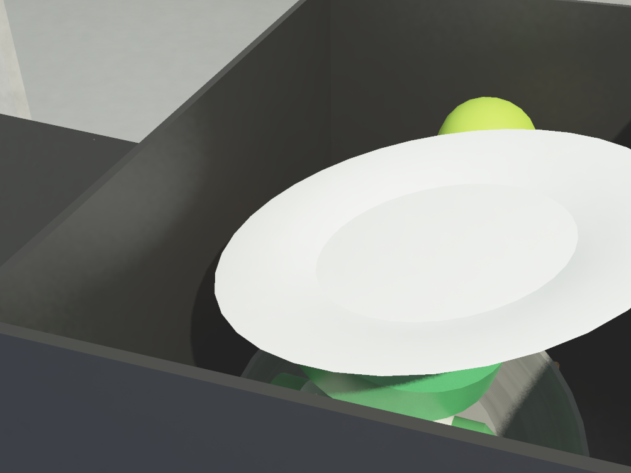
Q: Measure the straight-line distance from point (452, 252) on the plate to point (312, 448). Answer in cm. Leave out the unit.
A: 15.2
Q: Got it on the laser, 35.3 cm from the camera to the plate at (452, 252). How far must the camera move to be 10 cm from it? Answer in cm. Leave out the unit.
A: 25.3
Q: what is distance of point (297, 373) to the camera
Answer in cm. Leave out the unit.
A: 43.9
